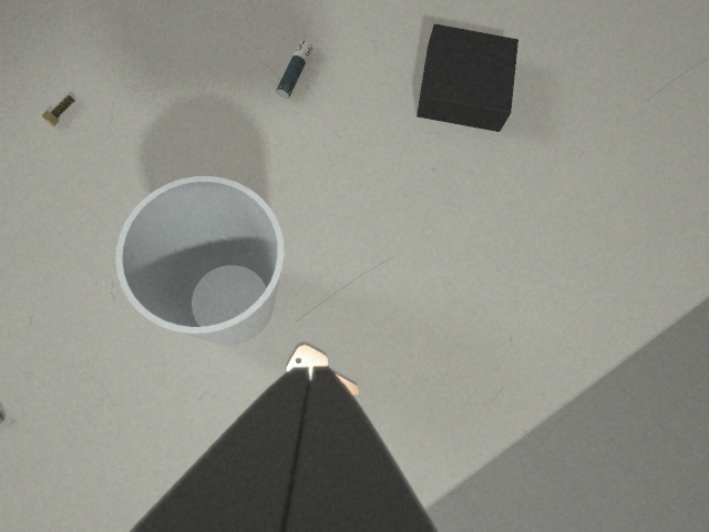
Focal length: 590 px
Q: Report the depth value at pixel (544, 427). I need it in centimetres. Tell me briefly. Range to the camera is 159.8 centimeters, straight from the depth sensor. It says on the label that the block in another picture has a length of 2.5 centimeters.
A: The camera is separated from pixel (544, 427) by 159.8 centimeters.
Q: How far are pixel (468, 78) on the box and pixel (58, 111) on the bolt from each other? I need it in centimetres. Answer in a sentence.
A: Measured in 3D, the distance from pixel (468, 78) on the box to pixel (58, 111) on the bolt is 37.7 centimeters.
